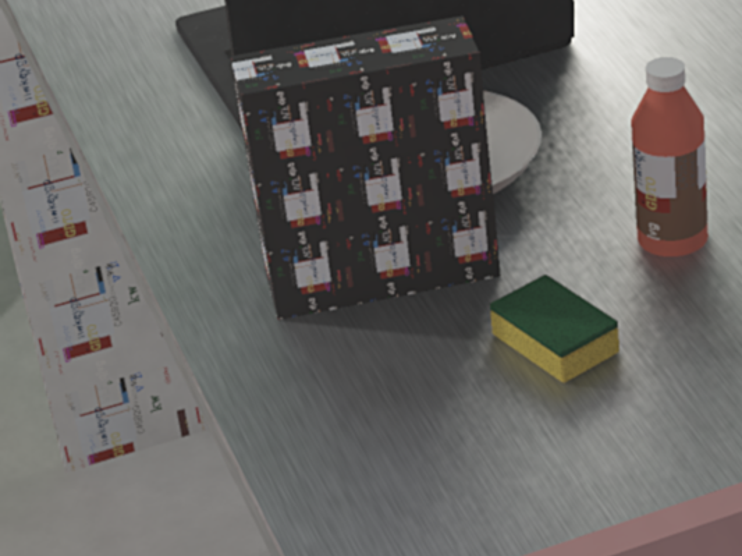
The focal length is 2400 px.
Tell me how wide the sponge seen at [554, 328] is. 0.2 ft
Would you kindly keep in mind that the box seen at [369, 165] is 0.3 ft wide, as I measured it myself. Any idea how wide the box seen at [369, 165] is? 0.3 ft
